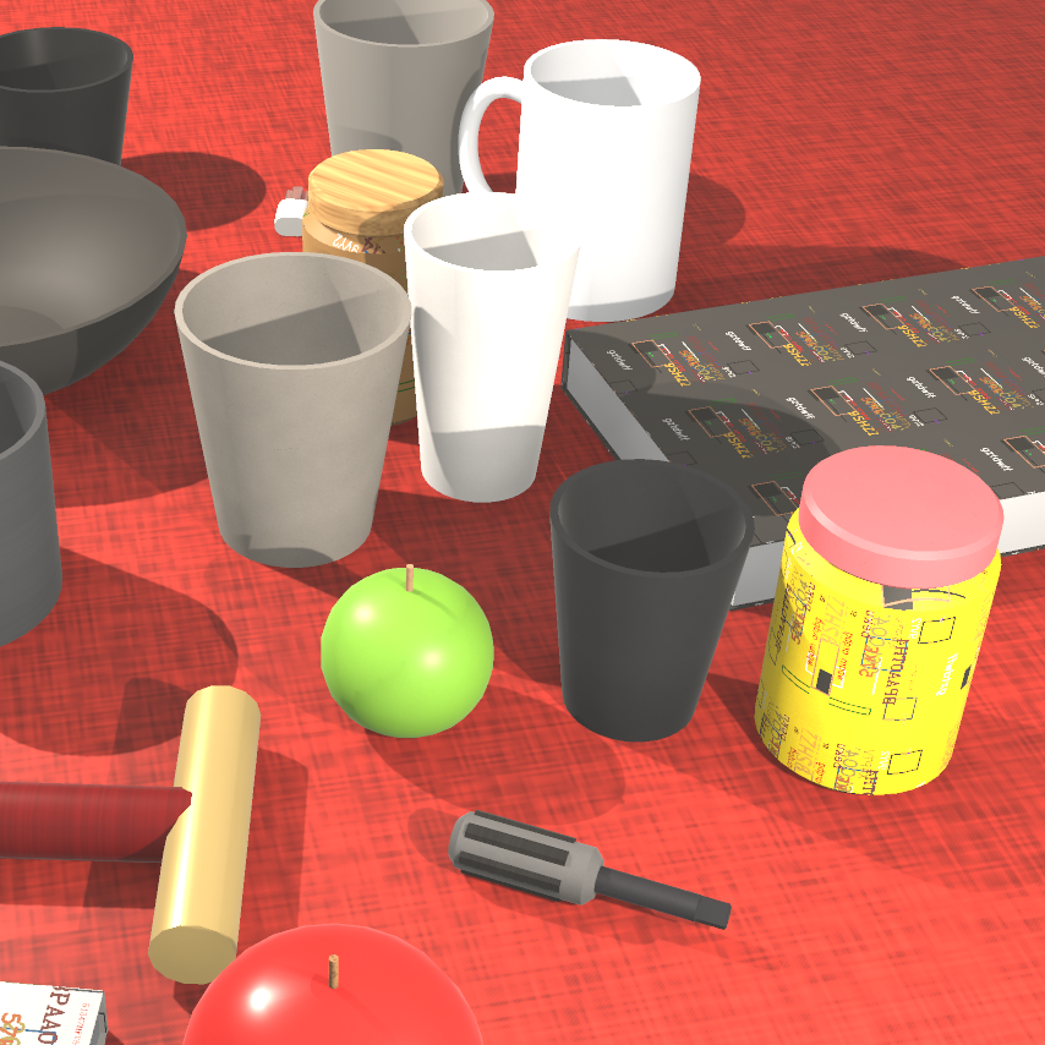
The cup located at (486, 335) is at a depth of 0.74 m.
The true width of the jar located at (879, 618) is 0.07 m.
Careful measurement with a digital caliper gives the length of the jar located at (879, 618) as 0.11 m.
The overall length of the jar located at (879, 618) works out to 0.11 m.
